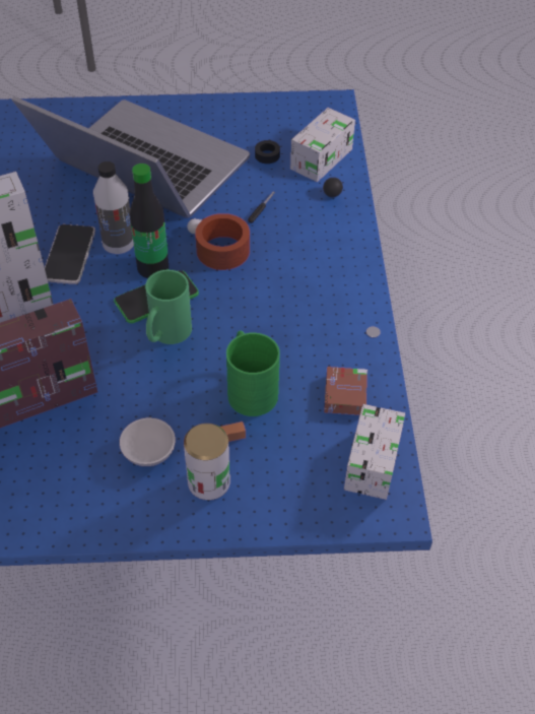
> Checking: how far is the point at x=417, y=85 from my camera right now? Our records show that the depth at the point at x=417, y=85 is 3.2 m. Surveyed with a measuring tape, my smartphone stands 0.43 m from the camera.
3.2 m.
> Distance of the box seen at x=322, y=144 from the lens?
1.88 m.
